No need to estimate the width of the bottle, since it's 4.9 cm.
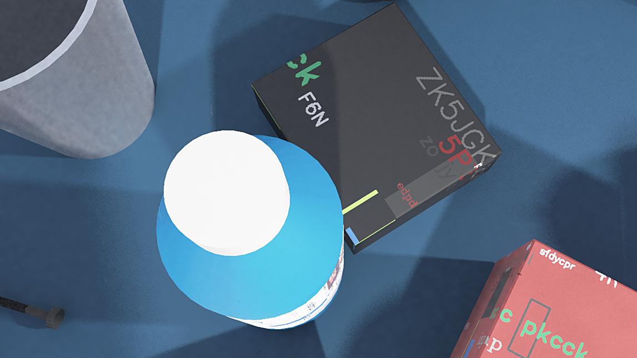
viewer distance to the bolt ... 24.2 cm.
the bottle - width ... 4.9 cm.
